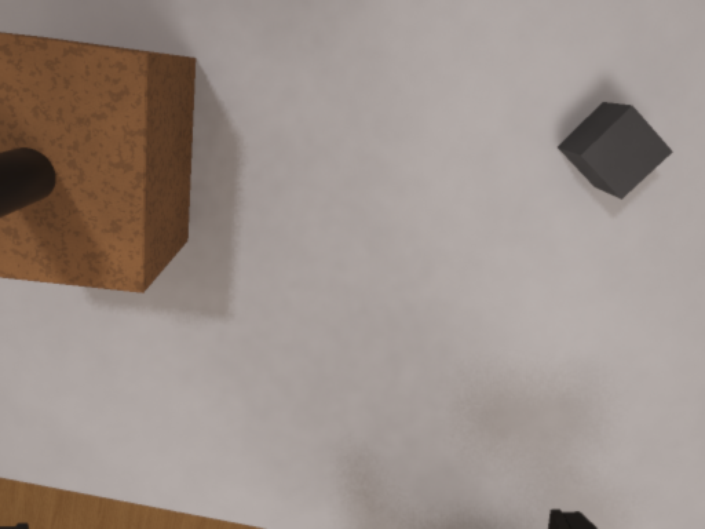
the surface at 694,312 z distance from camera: 38.6 centimetres
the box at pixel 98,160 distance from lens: 25.4 centimetres
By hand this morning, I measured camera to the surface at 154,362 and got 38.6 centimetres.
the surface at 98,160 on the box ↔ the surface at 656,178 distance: 31.5 centimetres
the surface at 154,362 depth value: 38.6 centimetres
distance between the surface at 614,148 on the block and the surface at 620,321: 13 centimetres
